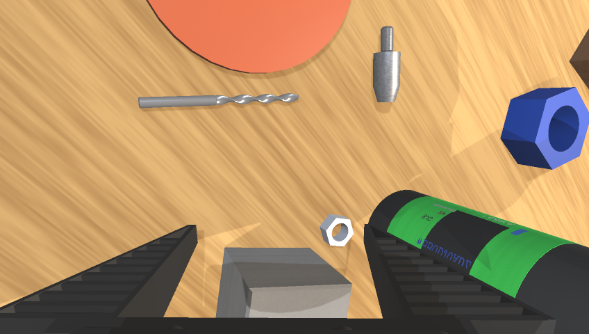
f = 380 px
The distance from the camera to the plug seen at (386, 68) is 16.3 cm.
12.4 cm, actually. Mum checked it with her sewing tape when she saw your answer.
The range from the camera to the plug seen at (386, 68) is 12.4 cm.
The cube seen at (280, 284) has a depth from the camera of 9.9 cm.
